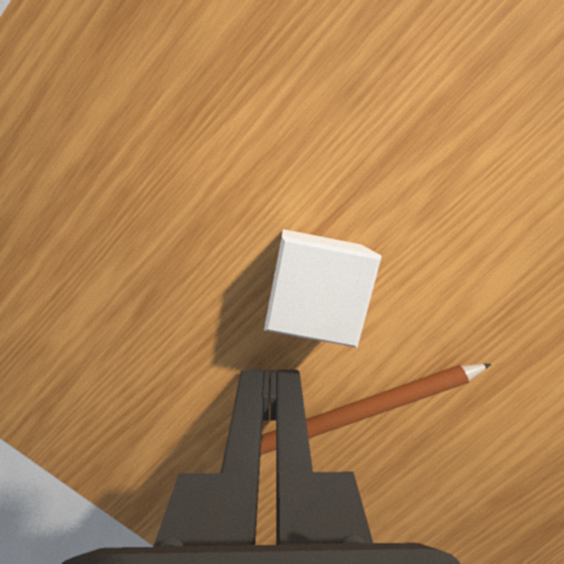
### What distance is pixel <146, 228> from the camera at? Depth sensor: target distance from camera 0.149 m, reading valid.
0.149 m.

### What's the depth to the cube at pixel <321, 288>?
About 0.118 m.

